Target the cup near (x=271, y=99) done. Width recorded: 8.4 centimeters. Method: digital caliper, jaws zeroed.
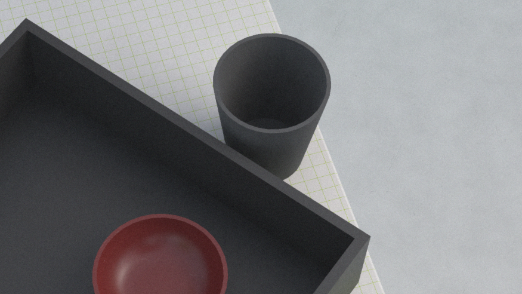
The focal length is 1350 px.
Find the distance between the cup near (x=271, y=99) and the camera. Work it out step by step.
Real size ≈ 8.4 cm, as given
Edges: (213, 76), (318, 121)
Apparent size = √((318 − 213)² + (121 − 76)²) = 114 px
Distance = focal length × real size / apparent size = 1350 × 8.4 / 114 = 99.5 cm
